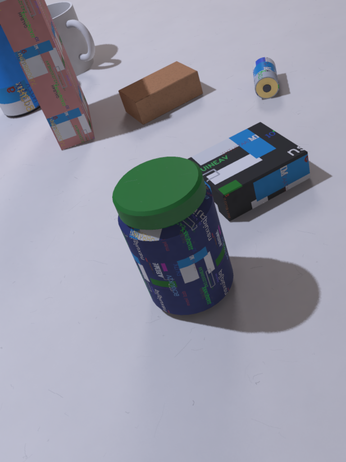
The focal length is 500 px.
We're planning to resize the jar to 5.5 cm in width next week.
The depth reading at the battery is 53.8 cm.
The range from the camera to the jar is 30.4 cm.
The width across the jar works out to 6.1 cm.
